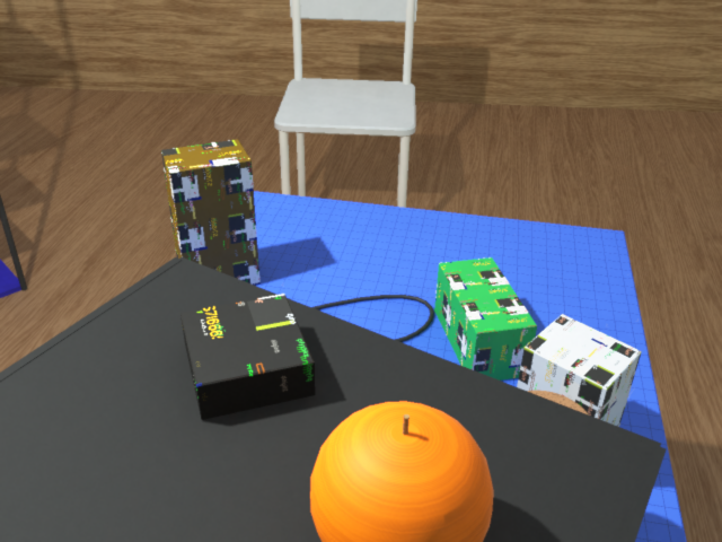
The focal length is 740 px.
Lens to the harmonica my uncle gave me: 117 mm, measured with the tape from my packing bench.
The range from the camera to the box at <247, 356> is 435 mm.
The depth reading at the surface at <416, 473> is 305 mm.
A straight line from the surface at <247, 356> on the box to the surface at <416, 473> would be 162 mm long.
